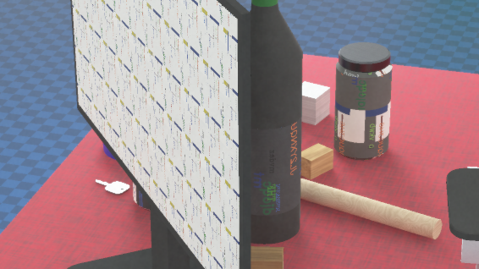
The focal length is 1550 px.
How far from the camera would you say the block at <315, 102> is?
7 feet

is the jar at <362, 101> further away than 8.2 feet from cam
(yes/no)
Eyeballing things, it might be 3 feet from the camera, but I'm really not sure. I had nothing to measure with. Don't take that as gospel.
no

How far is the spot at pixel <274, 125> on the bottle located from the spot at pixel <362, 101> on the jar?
0.8 feet

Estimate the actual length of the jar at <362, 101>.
0.5 feet

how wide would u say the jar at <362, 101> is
0.2 feet

